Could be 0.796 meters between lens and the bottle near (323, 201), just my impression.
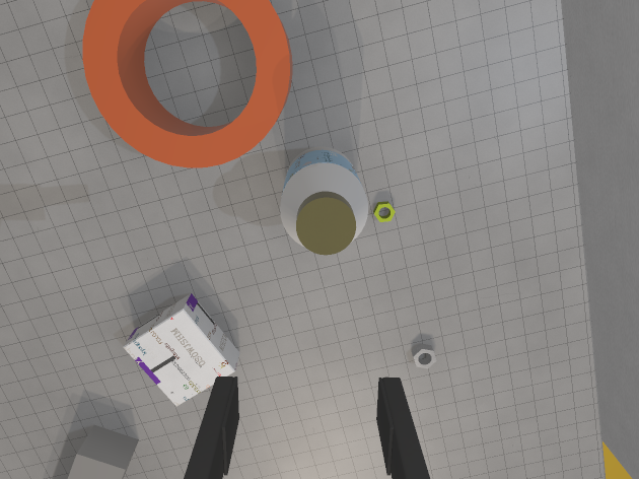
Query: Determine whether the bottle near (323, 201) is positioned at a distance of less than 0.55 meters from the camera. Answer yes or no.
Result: yes
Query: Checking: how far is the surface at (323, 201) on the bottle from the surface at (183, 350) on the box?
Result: 0.178 meters
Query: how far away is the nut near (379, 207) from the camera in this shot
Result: 0.347 meters
